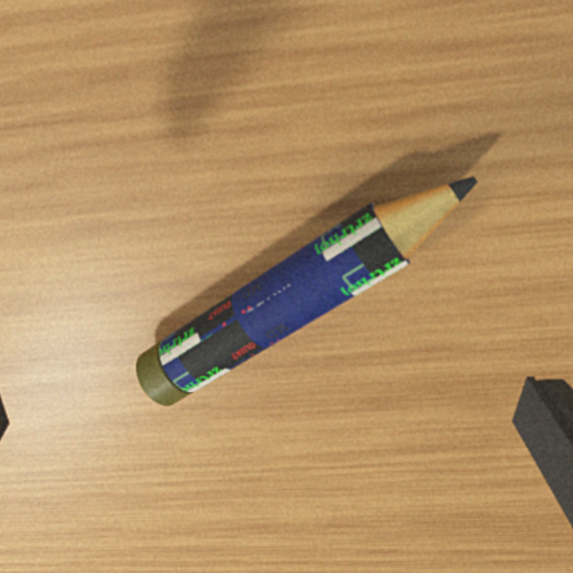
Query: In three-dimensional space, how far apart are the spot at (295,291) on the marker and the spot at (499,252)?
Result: 5.9 cm
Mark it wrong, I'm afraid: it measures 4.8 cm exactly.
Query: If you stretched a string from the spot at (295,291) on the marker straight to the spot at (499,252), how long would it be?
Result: 4.8 cm
